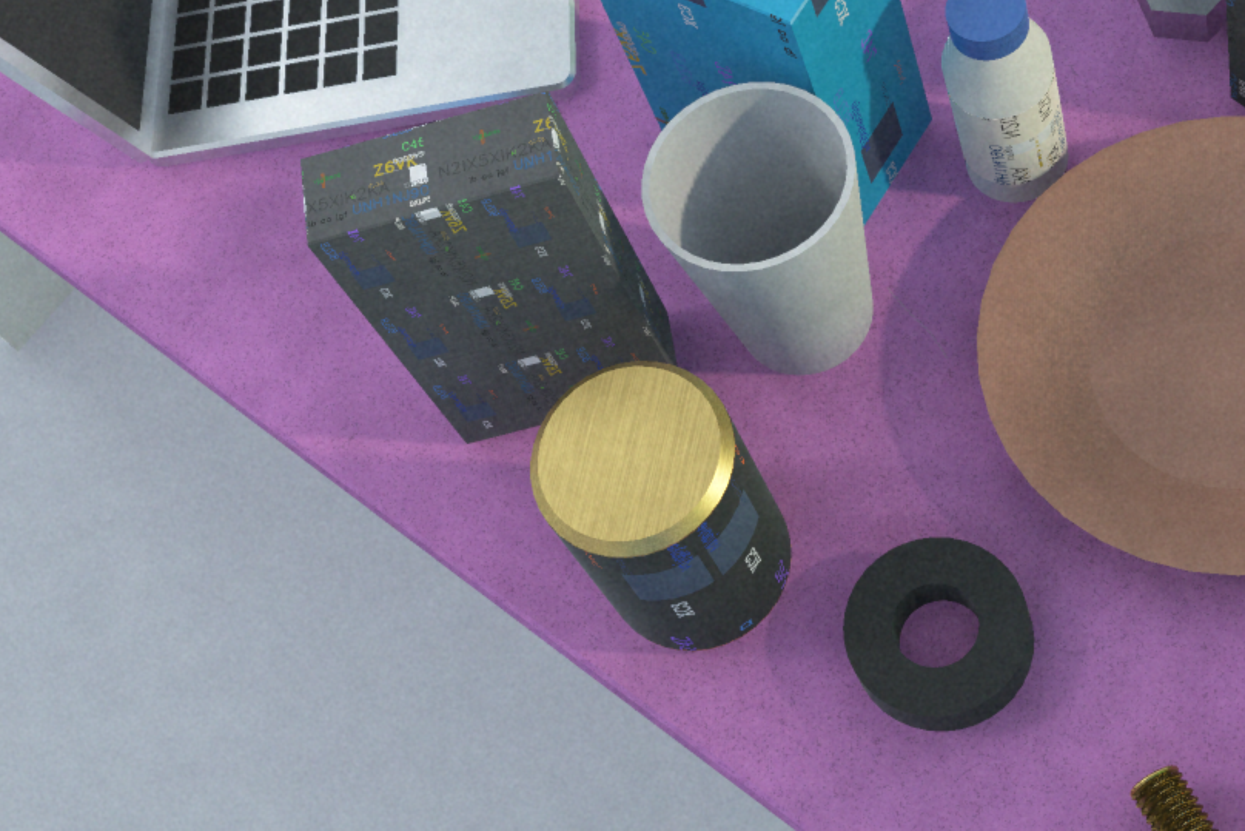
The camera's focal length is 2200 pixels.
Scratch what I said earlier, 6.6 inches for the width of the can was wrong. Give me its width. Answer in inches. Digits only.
2.8
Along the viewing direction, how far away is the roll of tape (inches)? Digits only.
31.2
